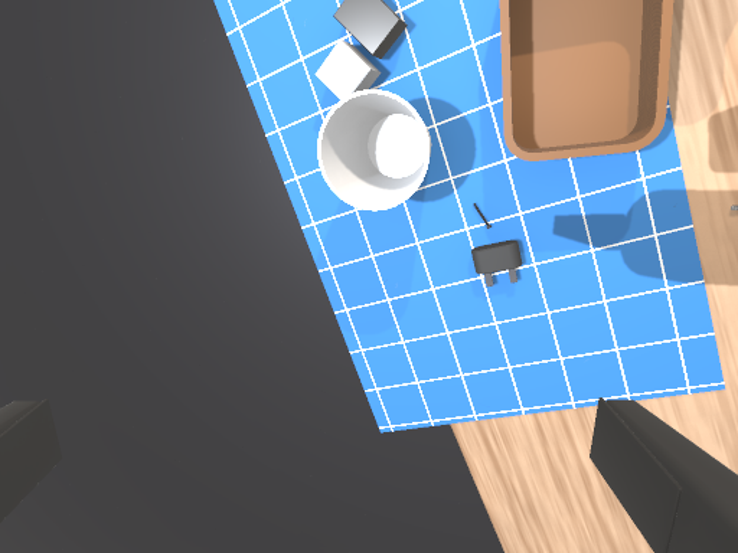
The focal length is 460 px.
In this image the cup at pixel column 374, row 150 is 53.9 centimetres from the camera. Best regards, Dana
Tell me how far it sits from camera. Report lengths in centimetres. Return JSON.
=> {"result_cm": 53.9}
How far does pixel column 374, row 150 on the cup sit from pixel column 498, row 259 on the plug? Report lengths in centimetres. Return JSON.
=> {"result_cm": 19.2}
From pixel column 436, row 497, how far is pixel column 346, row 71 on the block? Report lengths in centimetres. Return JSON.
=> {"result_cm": 206.5}
